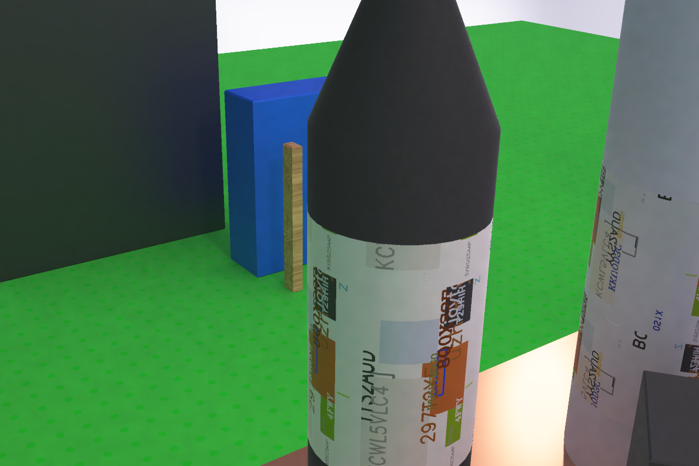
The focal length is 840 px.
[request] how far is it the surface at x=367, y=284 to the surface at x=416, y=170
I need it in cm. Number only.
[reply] 5
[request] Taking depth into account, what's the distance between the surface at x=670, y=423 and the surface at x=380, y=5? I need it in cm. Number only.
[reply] 18
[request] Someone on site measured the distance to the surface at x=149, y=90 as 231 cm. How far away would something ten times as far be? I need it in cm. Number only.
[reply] 2310
